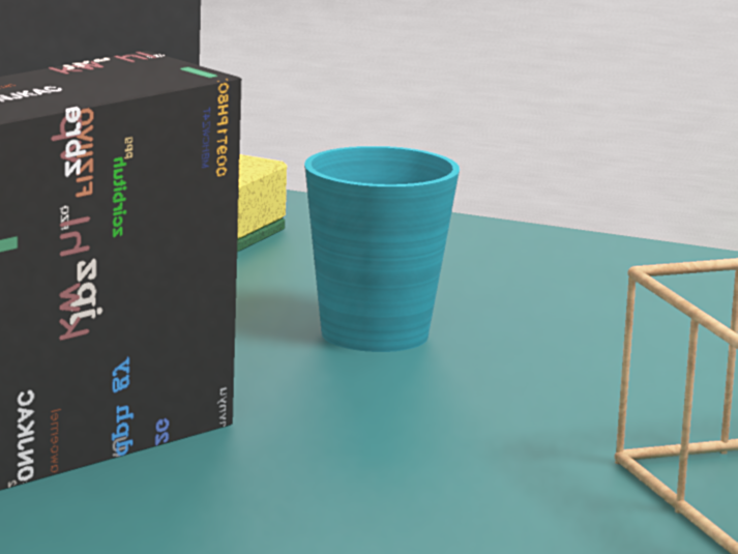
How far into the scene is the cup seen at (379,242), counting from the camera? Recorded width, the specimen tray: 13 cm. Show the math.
Physical span ~ 5.9 cm
Edges: (313, 249), (444, 249)
Span in pixels = 444 - 313 = 131 px
Focal length ~ 2910 px
Depth = focal length * physical span / span in pixels = 2910 * 5.9 / 131 = 131.1 cm
